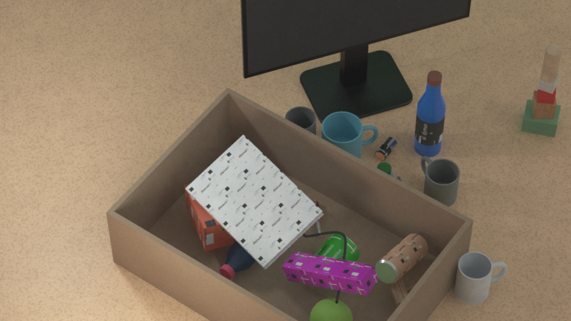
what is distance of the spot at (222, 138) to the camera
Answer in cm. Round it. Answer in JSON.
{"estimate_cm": 345}
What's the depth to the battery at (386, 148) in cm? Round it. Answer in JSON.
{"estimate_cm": 346}
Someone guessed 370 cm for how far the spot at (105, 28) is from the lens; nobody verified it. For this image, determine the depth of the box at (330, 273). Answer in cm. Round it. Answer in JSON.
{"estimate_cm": 310}
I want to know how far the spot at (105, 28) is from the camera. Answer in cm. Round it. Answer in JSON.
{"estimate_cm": 372}
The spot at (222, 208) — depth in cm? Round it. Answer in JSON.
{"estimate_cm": 322}
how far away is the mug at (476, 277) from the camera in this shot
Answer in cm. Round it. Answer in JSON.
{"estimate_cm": 328}
